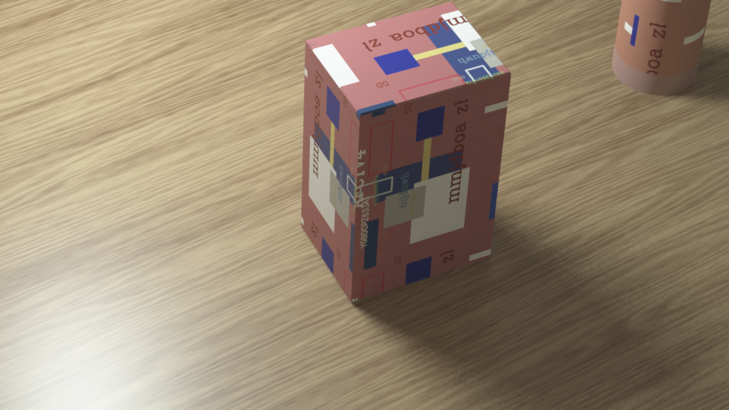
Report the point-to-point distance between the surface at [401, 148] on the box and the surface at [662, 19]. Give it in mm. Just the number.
227

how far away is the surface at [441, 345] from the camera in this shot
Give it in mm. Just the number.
984

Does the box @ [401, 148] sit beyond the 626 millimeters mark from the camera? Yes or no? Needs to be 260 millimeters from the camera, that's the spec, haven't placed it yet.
yes

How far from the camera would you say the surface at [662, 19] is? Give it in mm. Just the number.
1098

